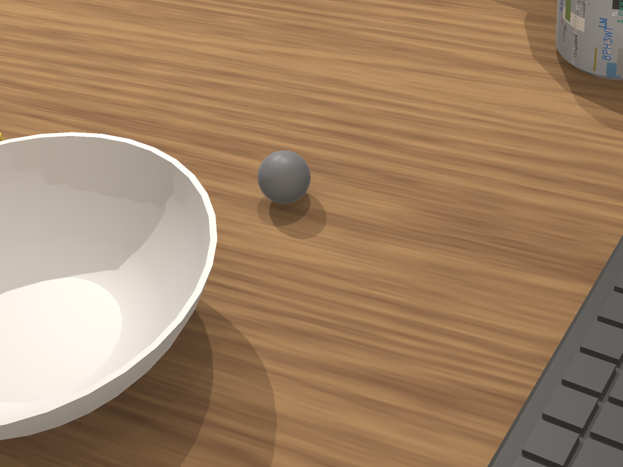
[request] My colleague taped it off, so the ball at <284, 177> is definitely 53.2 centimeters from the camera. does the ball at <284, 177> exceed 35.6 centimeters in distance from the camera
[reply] Yes
